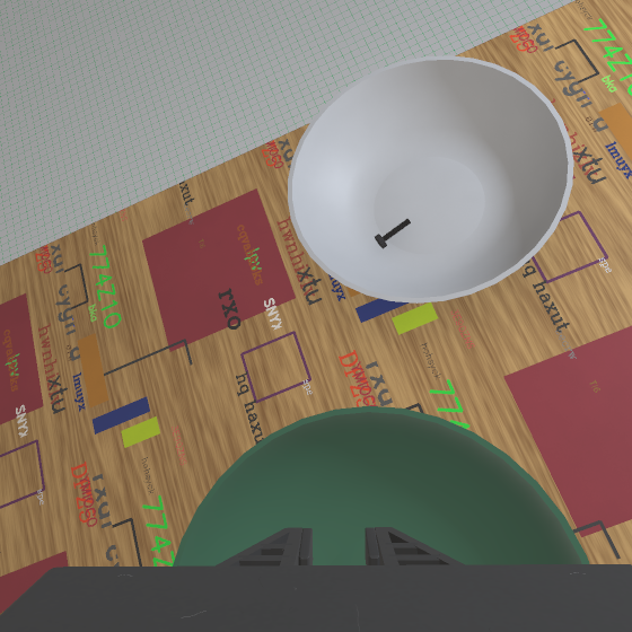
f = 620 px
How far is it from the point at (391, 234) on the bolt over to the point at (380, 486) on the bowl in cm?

roughly 15.5 cm

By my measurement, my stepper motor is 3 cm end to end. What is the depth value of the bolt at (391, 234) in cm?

roughly 39.6 cm

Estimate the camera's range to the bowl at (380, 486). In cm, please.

roughly 34.3 cm

